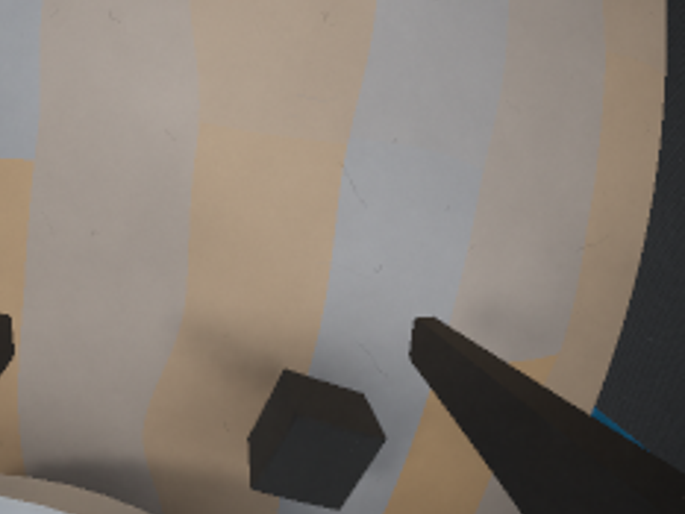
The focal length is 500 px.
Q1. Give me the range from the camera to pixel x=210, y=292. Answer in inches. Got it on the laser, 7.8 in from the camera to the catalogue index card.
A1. The camera is 6.6 in from pixel x=210, y=292.

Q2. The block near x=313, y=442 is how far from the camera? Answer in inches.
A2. Roughly 6 in from the viewpoint.

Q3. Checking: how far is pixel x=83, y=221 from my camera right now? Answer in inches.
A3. About 6 in from the camera.

